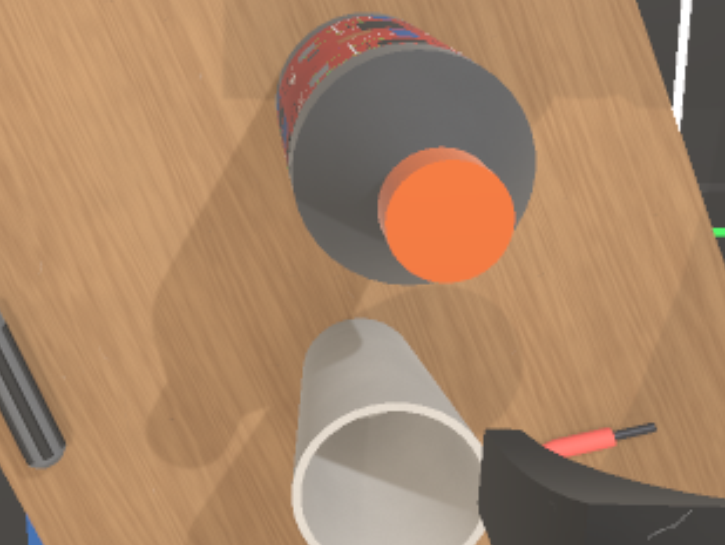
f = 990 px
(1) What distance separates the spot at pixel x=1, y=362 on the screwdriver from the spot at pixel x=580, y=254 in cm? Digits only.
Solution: 23.7
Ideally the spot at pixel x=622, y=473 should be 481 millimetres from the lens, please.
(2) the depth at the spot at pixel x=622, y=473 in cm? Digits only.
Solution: 45.7
